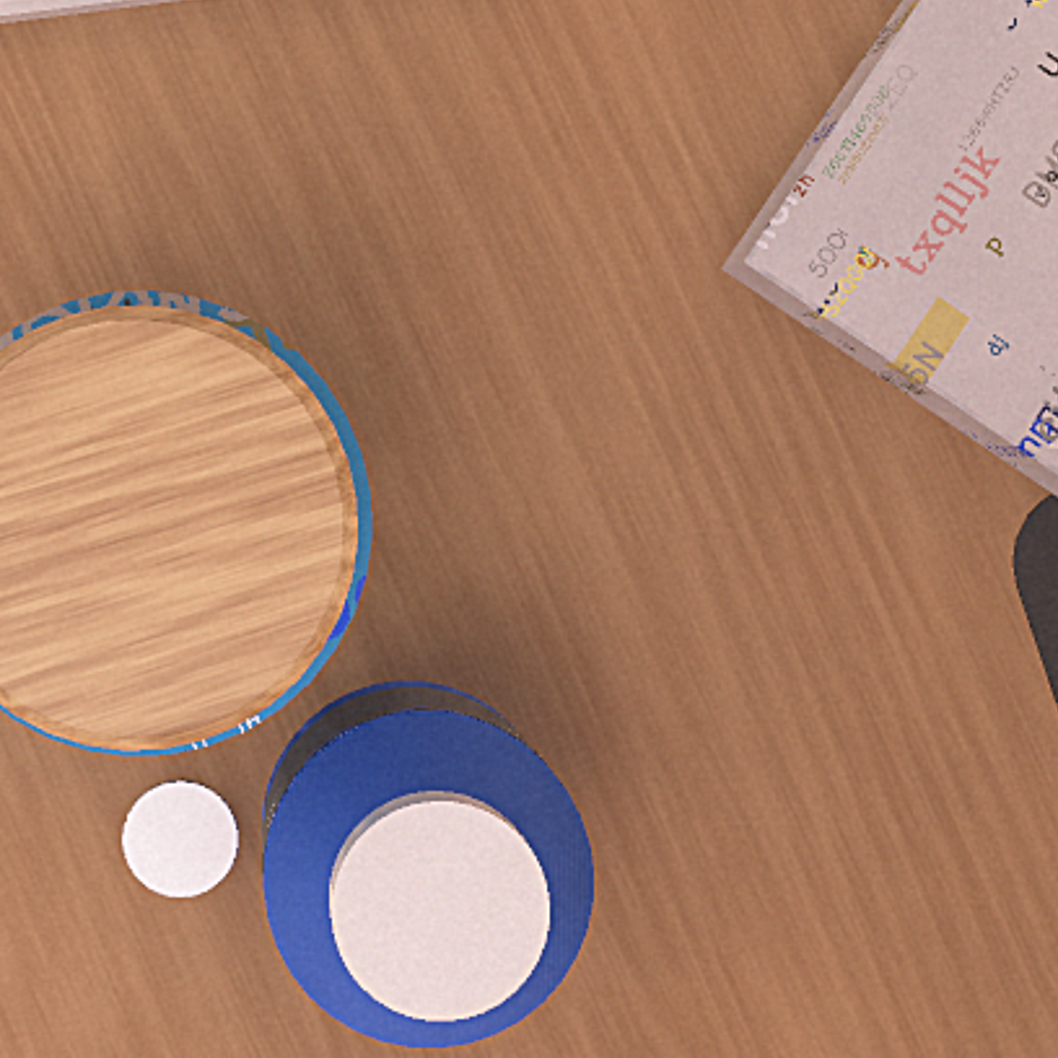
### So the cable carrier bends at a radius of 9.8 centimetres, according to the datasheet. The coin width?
That'd be about 1.9 centimetres.

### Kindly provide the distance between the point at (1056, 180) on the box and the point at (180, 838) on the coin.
It's about 17.7 centimetres.

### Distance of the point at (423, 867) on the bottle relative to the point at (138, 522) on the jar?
My estimate is 6.9 centimetres.

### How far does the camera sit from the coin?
Roughly 57.6 centimetres from the viewpoint.

